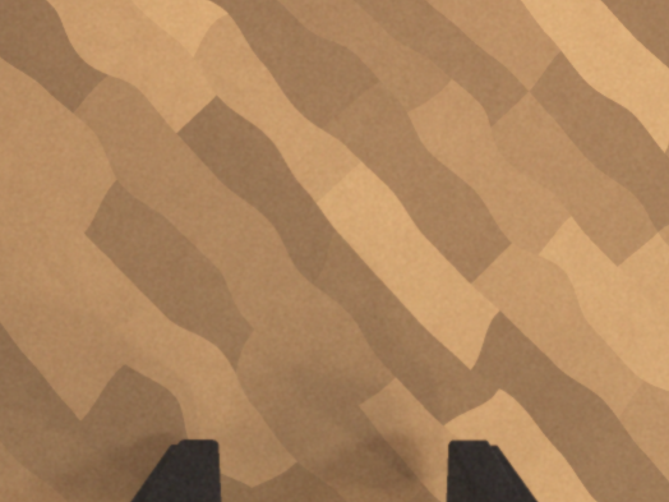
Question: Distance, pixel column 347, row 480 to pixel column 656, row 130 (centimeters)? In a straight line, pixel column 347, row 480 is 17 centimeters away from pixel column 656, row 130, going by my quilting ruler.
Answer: That's given as 17 centimeters.

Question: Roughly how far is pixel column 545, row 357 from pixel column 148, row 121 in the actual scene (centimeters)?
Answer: I get 16.3 centimeters.

